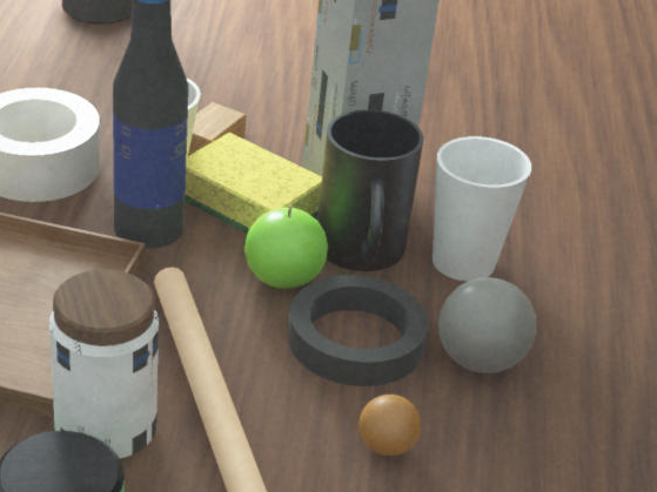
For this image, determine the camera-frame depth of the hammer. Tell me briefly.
Close to 87.6 cm.
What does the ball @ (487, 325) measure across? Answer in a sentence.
It's about 6.9 cm across.
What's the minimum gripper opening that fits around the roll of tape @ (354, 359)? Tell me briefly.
Something like 10.3 cm.
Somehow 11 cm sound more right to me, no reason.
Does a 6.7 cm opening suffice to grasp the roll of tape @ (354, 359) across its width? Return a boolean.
false
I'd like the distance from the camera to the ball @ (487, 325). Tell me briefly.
95.8 cm from the camera.
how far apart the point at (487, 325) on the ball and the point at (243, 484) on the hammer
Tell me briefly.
Straight line: 22.4 cm.
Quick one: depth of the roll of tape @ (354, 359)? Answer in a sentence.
It's roughly 97.6 cm from the lens.
